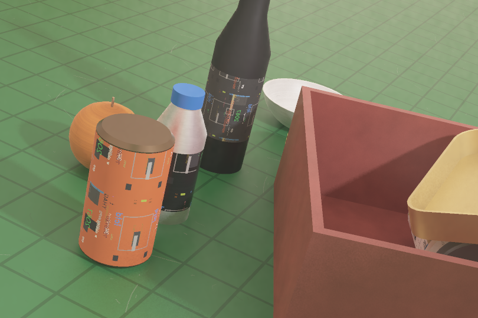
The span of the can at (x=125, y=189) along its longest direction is 13.3 centimetres.
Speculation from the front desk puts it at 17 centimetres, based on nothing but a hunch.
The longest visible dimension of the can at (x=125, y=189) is 13.3 centimetres.
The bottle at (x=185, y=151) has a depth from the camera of 75.6 centimetres.
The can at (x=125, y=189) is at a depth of 67.1 centimetres.
